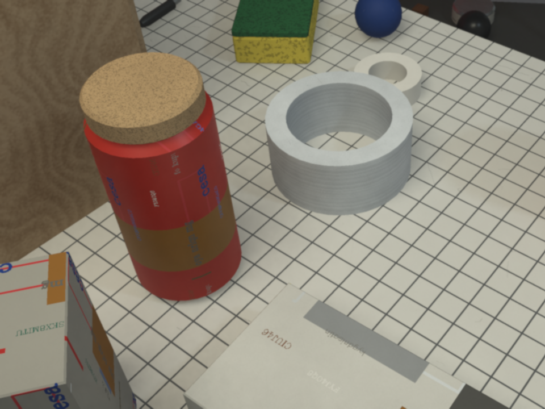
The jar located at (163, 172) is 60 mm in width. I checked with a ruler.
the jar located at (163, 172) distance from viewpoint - 356 mm
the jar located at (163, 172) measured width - 60 mm
